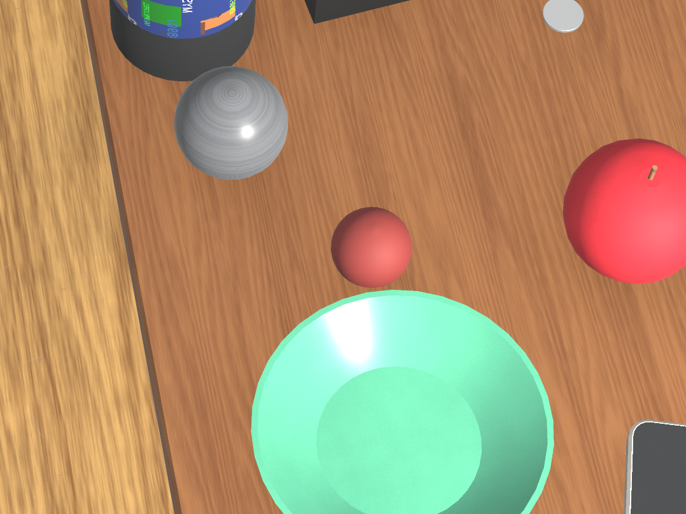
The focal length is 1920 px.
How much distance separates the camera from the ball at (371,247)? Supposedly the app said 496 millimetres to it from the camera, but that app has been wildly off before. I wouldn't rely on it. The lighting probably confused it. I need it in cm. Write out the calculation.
Actual size ~ 3.9 cm
Opposite edges: (331, 247), (412, 247)
Size in the image = 412 - 331 = 81 px
Depth = focal length * actual size / size in the image = 1920 * 3.9 / 81 = 92.4 cm
